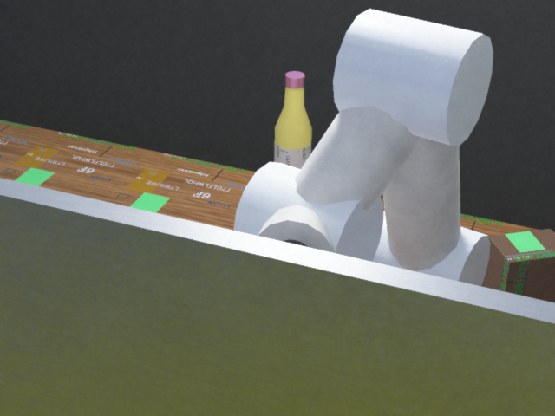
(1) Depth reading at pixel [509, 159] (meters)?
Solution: 1.849
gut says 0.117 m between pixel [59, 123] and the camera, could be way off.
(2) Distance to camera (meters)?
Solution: 2.226
